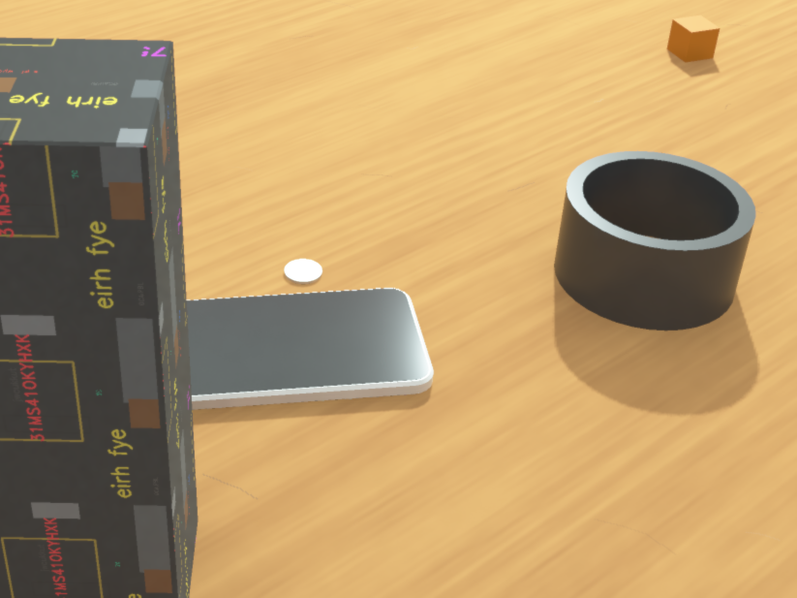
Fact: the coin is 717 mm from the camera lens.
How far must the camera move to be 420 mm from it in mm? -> 297 mm
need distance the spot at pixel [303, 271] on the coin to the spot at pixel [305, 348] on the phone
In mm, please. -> 81 mm
